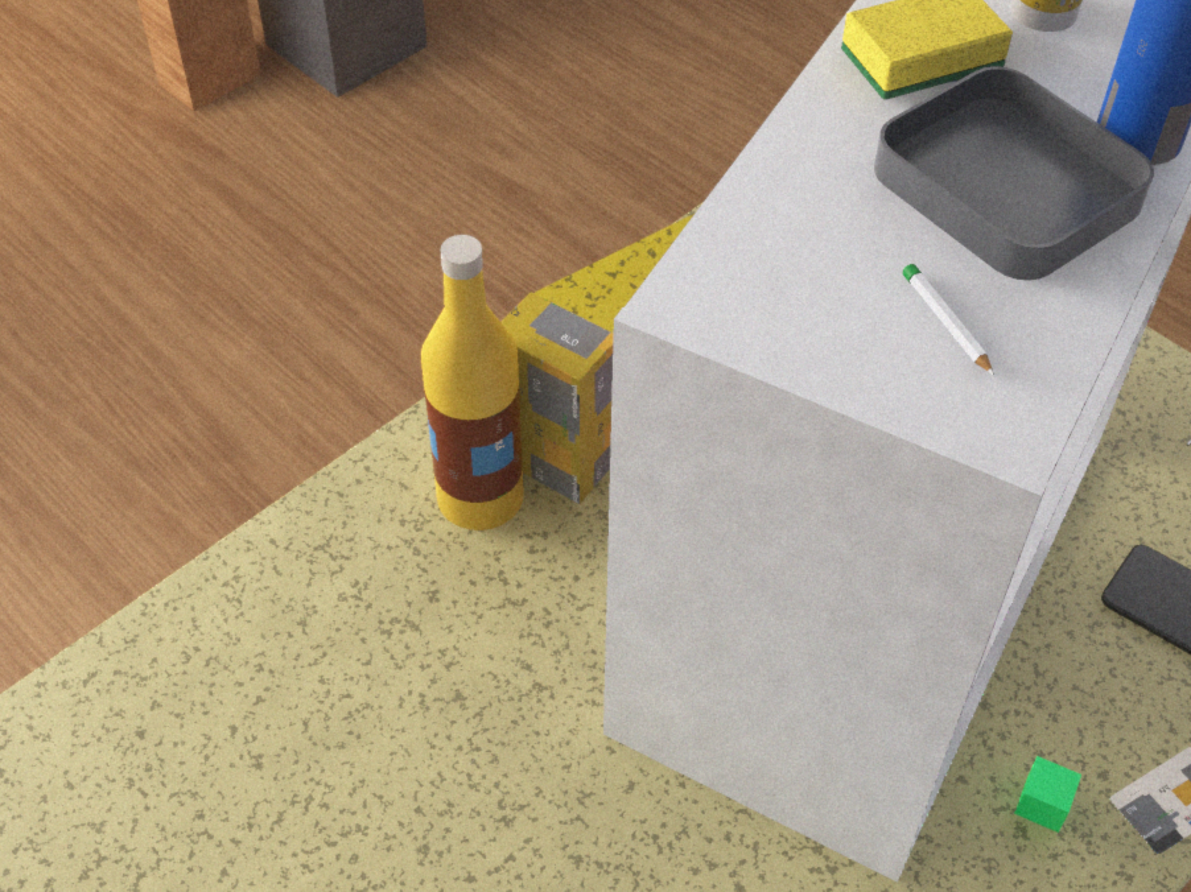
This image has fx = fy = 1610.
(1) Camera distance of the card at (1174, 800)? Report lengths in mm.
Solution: The range from the camera to the card at (1174, 800) is 1228 mm.
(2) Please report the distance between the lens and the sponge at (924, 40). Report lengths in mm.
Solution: The sponge at (924, 40) sits 1008 mm from the camera.
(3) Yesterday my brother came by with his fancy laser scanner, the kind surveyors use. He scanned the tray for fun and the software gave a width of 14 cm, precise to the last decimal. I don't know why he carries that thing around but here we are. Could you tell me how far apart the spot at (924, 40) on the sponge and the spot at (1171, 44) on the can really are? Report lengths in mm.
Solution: The spot at (924, 40) on the sponge and the spot at (1171, 44) on the can are 157 mm apart.
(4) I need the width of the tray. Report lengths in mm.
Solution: The physical width of the tray comes out to 140 mm.
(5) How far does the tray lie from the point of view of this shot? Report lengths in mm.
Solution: The camera sees the tray at a depth of 955 mm.
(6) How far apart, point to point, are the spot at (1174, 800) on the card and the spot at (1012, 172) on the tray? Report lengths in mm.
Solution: The spot at (1174, 800) on the card and the spot at (1012, 172) on the tray are 538 mm apart.
